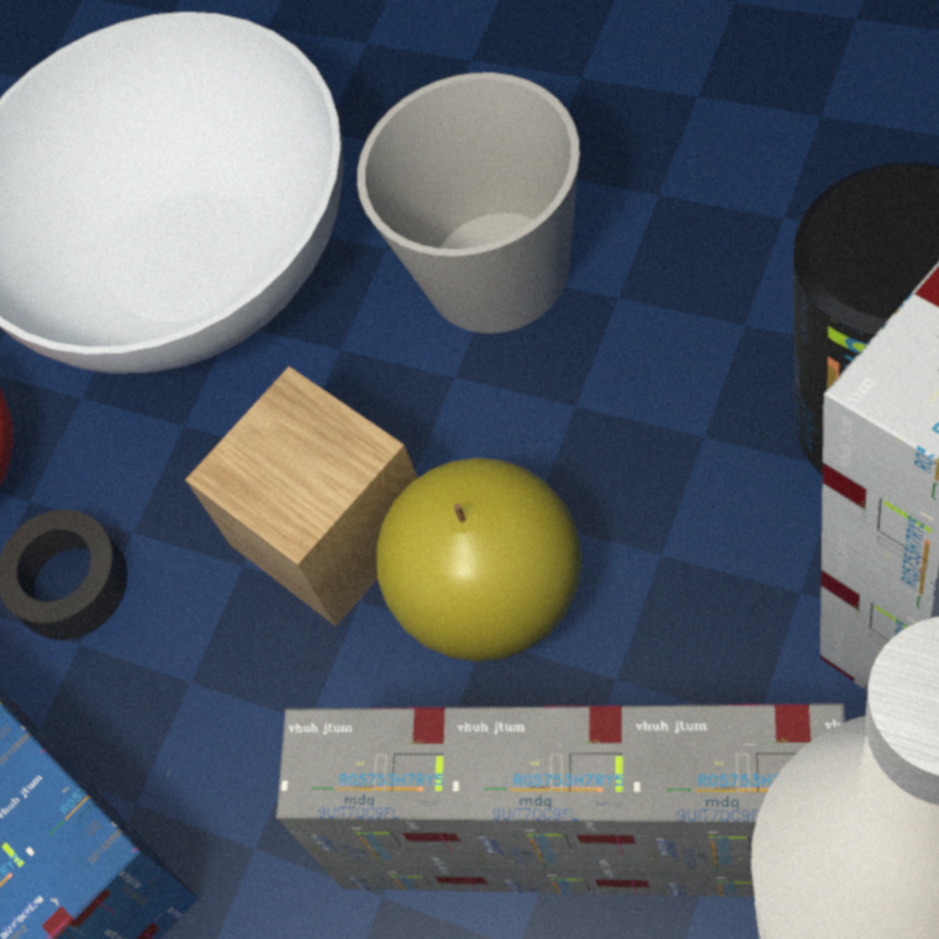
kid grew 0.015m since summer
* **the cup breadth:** 0.08m
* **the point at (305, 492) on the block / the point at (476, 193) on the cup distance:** 0.17m
